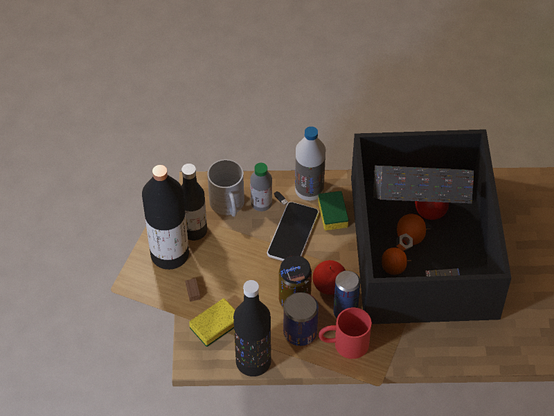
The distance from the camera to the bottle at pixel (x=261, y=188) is 3 meters.
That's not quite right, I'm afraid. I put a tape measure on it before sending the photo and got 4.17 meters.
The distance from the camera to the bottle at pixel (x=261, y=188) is 4.17 meters.
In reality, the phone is 0.11 meters wide.
